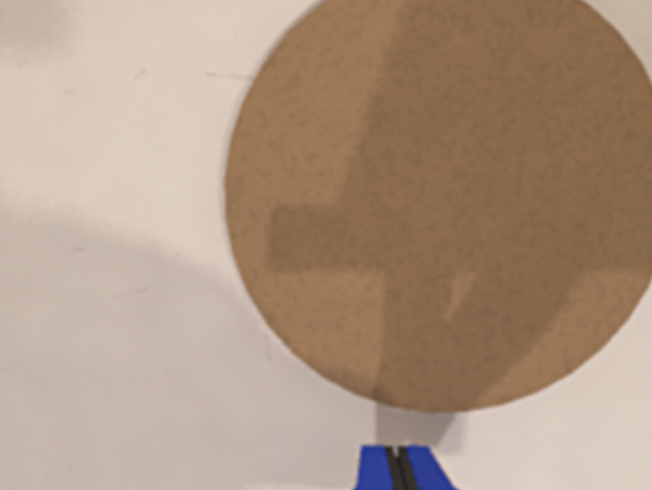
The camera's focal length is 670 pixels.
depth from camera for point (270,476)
16.4 cm

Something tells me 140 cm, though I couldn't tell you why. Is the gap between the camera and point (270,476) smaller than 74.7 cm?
Yep

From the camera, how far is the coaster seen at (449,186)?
15.1 cm

